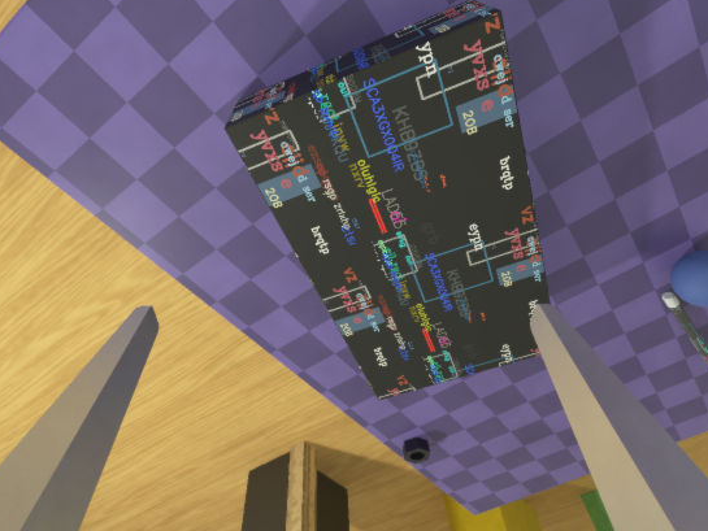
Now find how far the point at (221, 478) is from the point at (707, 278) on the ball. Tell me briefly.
Looks like 1881 millimetres.

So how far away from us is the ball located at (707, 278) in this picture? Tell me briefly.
Depth: 328 millimetres.

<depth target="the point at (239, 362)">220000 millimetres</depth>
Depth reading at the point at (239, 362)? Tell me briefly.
It looks closer to 1418 millimetres, so I'd double-check that 220000 millimetres.

